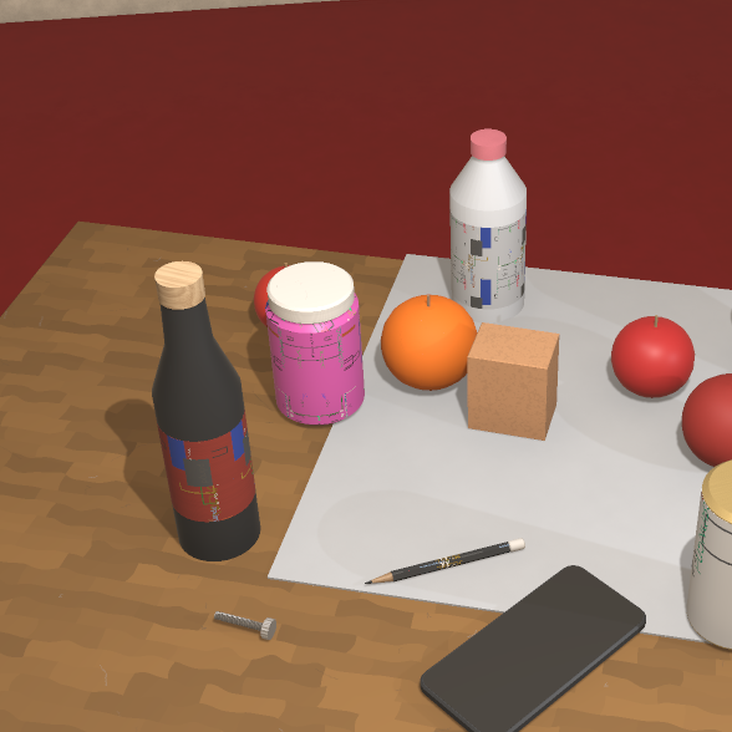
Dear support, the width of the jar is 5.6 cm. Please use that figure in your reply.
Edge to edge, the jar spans 5.6 cm.
